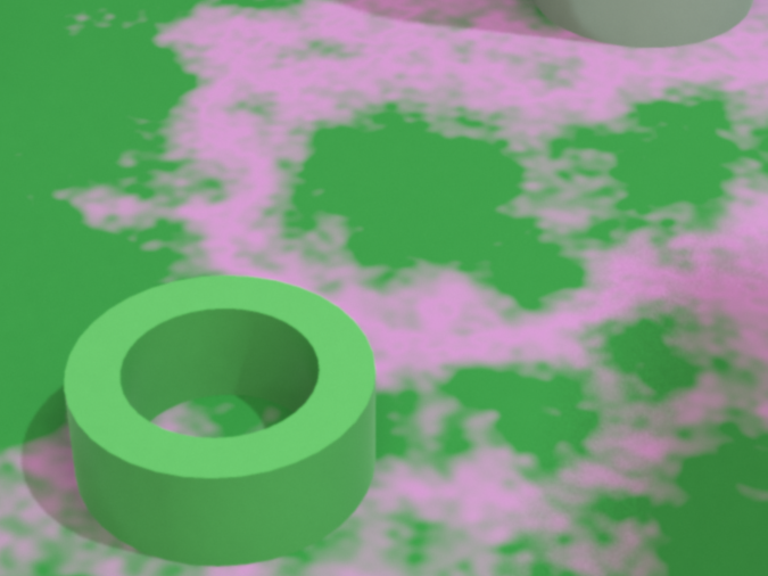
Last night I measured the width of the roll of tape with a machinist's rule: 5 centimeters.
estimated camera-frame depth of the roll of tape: 31 centimeters
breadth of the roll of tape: 5 centimeters
